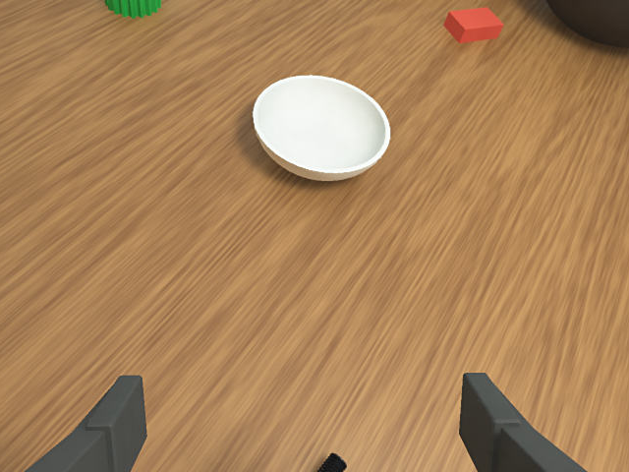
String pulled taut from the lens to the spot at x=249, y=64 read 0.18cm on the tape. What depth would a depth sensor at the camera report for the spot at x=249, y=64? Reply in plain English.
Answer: It looks closer to 41.6cm, so I'd double-check that 0.18cm.
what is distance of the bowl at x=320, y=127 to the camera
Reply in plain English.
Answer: 38.2cm from the camera.
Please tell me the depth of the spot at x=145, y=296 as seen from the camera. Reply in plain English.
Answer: Somewhere near 28.6cm.
